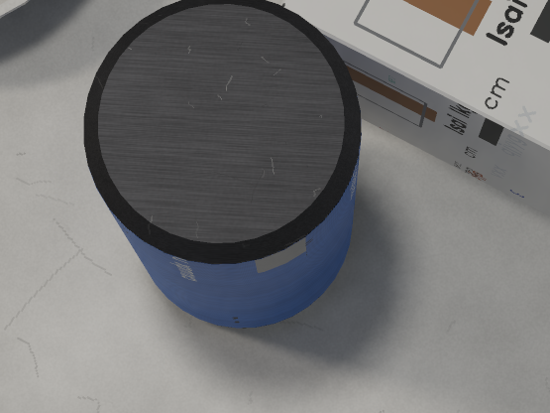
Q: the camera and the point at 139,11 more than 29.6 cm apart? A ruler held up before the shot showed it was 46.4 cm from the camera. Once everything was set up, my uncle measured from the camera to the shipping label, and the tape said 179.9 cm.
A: yep
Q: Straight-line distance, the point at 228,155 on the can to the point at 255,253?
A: It comes to 2.1 cm.
